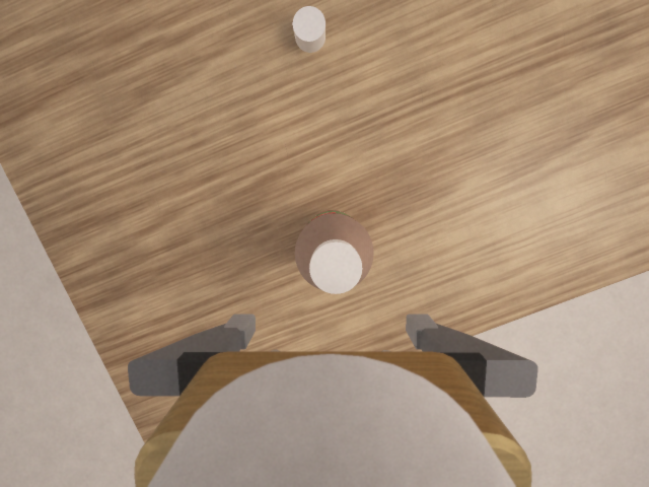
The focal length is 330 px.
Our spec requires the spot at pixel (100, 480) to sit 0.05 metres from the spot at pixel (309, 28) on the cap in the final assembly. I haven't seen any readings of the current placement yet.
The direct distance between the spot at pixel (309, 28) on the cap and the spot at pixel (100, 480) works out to 1.67 metres.
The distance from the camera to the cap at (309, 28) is 0.31 metres.
